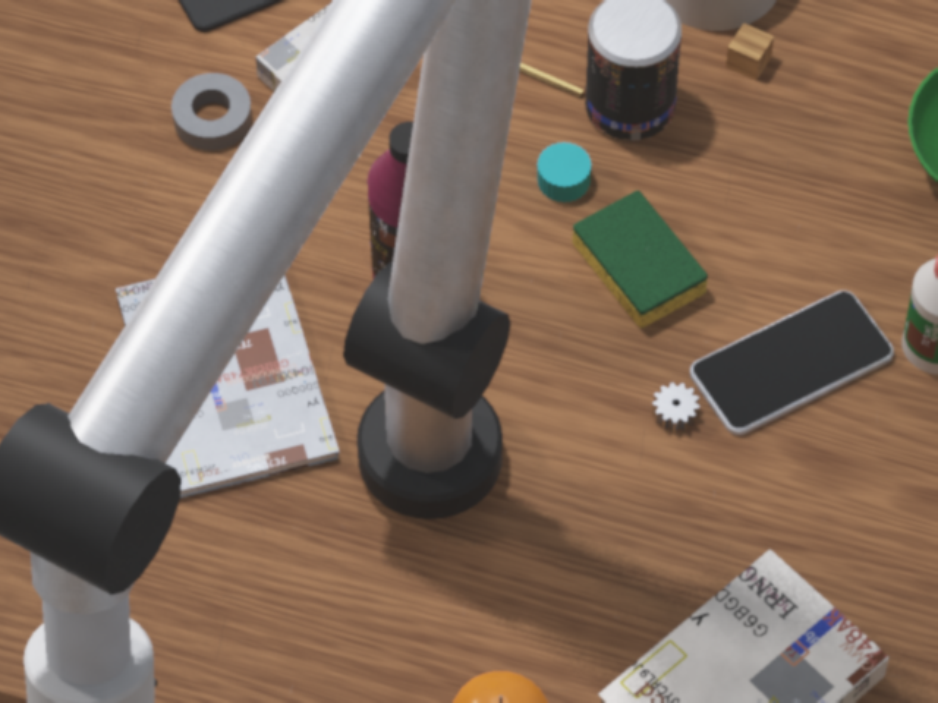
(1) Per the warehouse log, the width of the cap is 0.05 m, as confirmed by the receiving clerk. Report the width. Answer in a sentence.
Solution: In reality, the cap is 0.05 m wide.
